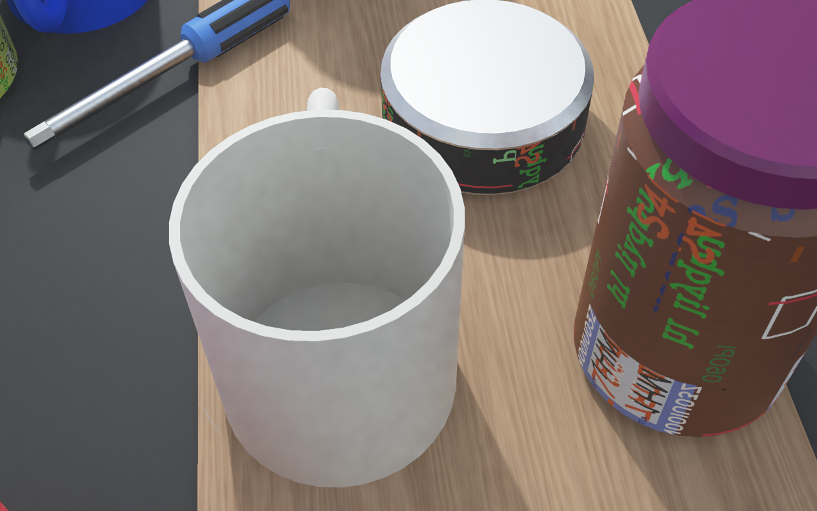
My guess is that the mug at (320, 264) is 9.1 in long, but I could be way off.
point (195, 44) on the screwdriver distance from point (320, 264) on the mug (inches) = 5.3
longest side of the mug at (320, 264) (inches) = 4.7
